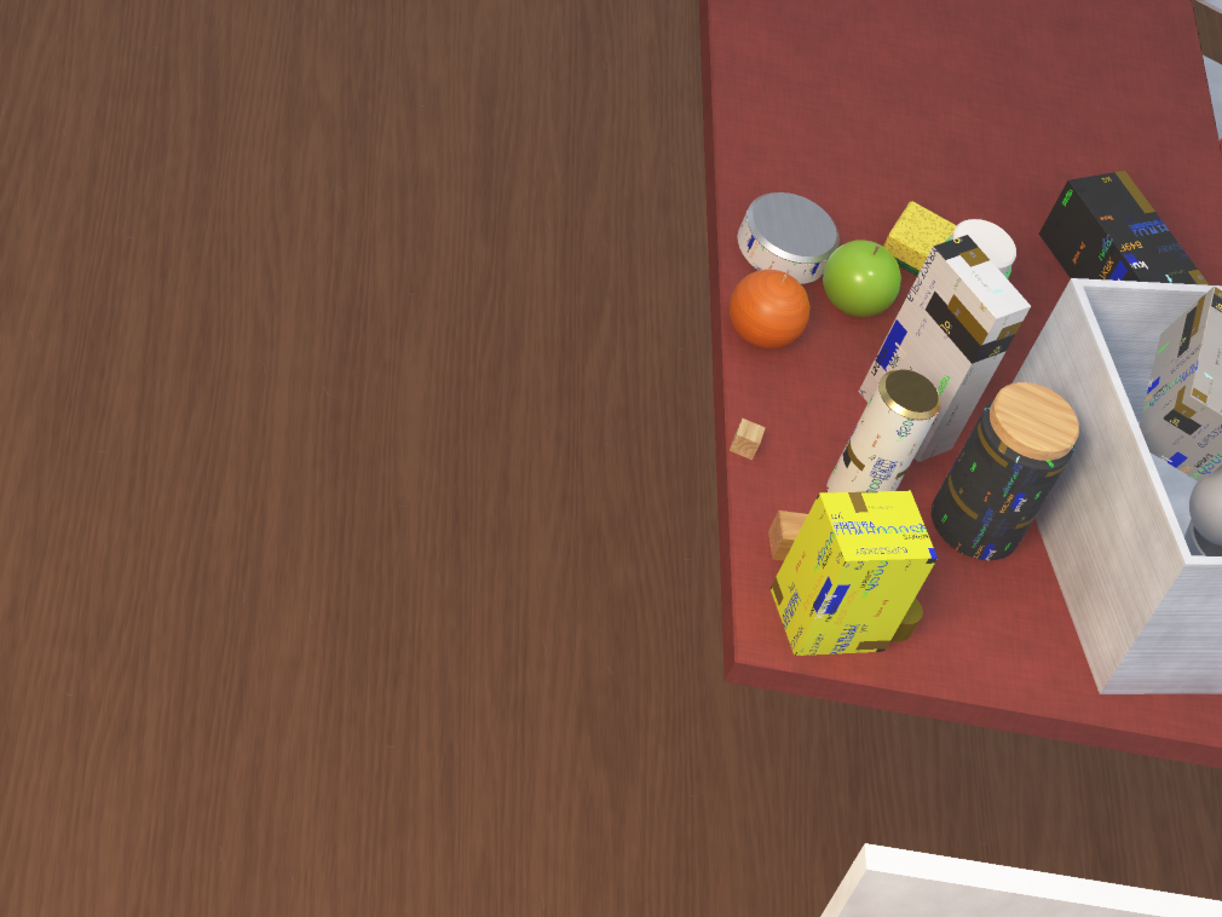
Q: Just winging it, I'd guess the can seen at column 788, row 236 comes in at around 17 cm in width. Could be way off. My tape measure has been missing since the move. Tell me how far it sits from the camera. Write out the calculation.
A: Real size ≈ 8.1 cm
Edges: (745, 218), (830, 255)
Size in the image = √((830 - 745)² + (255 - 218)²) = 93 px
Focal length ≈ 3200 px
Distance from the camera = focal length · real size / size in the image = 3200 · 8.1 / 93 = 278.7 cm
